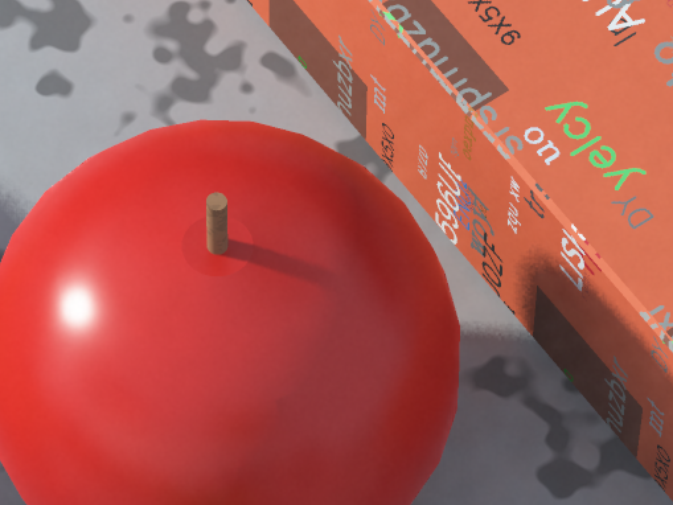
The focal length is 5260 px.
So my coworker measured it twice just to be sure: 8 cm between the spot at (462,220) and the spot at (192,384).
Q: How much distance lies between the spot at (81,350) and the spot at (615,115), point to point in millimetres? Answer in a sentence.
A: It comes to 88 mm.
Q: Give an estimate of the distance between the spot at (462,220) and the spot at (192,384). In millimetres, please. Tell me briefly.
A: 80 mm
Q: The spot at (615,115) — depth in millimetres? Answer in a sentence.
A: The depth is 728 mm.
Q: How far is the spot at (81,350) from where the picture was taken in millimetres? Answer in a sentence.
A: The depth is 690 mm.
